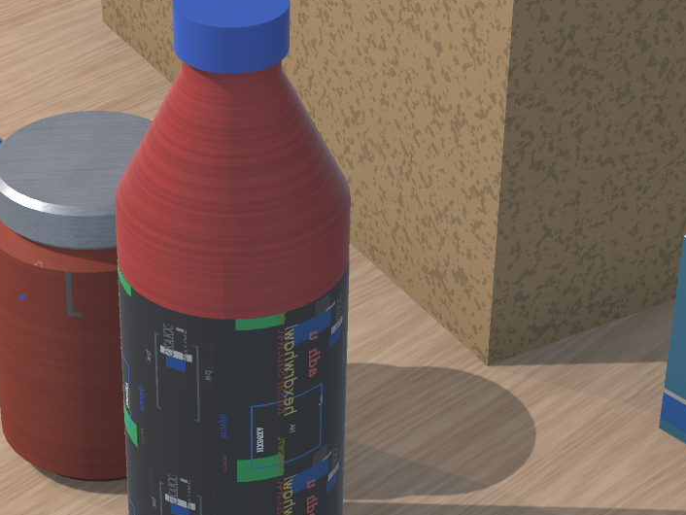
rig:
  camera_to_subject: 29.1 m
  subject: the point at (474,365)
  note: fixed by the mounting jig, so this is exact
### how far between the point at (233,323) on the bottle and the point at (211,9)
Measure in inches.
~3.3in

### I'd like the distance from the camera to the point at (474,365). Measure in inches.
About 29.1in, going by the photo. Is 29.1 m a typo?

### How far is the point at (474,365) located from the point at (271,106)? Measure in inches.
~8.4in

